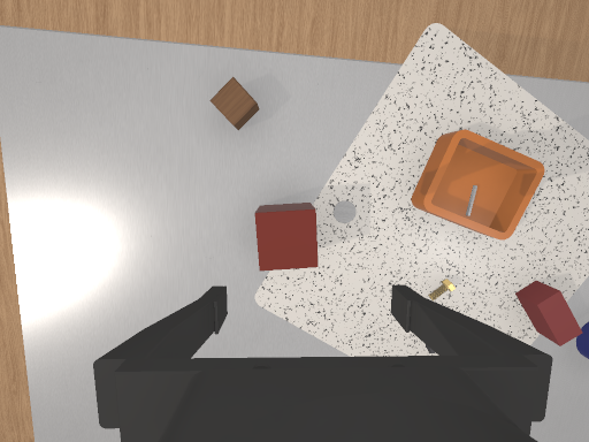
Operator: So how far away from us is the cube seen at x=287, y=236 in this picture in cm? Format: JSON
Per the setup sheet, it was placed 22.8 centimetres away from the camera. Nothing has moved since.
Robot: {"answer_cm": 22.8}
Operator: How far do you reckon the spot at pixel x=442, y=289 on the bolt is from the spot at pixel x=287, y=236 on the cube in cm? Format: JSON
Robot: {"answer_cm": 18.3}
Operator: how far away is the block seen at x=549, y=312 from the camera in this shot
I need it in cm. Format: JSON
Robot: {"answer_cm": 27.7}
